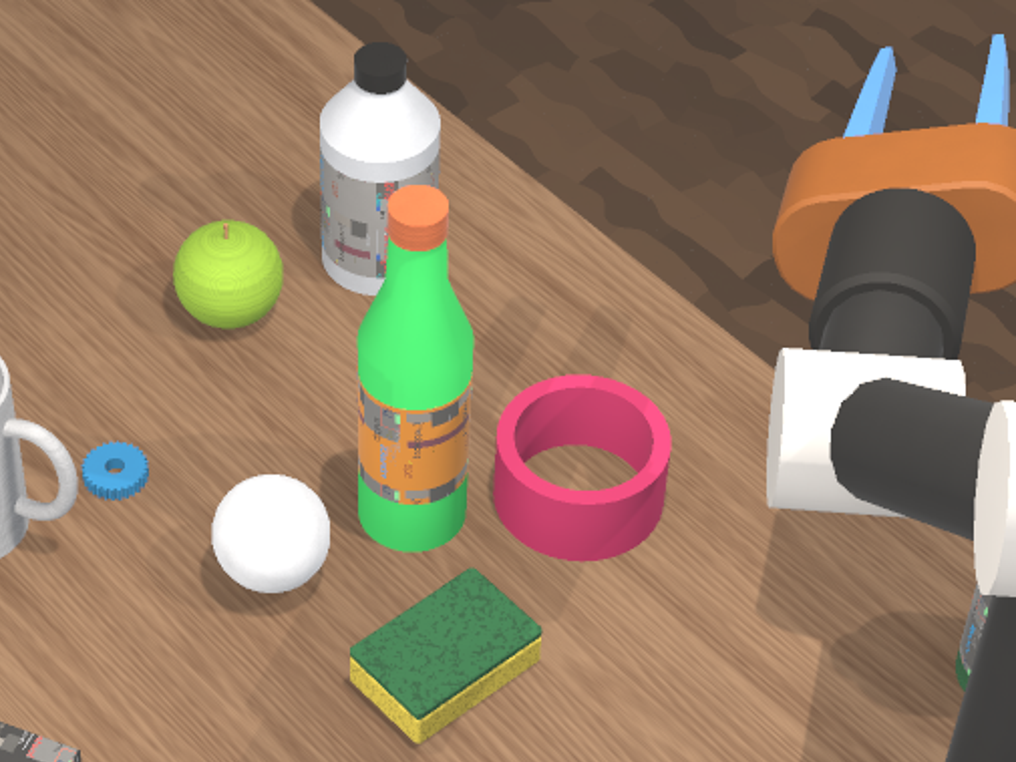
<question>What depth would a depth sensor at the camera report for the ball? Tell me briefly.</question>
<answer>I'd estimate 140 centimeters.</answer>
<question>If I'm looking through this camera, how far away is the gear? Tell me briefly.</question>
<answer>Somewhere near 149 centimeters.</answer>
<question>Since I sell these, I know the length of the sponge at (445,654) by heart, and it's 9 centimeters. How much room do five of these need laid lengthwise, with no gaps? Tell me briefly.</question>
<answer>It works out to 45 centimeters.</answer>
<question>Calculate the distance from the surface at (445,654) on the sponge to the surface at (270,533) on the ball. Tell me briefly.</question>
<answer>I get 11 centimeters.</answer>
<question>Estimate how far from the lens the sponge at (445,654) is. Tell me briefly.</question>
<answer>The camera is 137 centimeters from the sponge at (445,654).</answer>
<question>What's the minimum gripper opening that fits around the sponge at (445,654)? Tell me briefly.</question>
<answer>6 centimeters wide.</answer>
